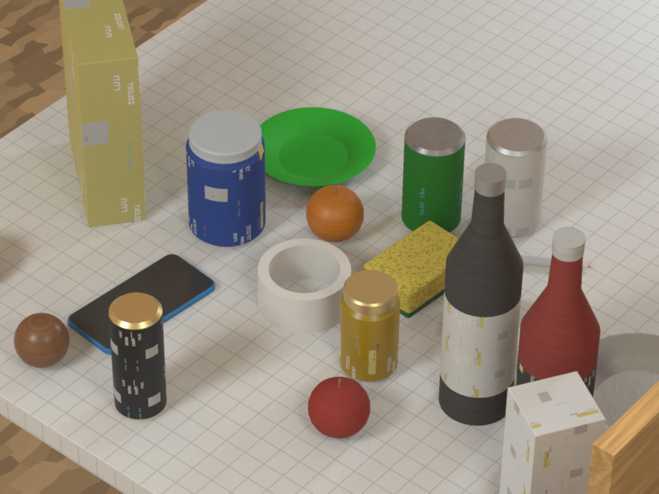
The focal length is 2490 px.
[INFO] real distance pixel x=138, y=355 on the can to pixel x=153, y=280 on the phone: 0.2 metres
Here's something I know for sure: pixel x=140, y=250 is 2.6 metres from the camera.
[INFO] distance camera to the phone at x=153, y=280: 2.6 metres
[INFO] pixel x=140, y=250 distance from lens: 2.6 metres
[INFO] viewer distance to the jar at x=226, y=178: 2.5 metres
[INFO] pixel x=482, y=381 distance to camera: 2.4 metres
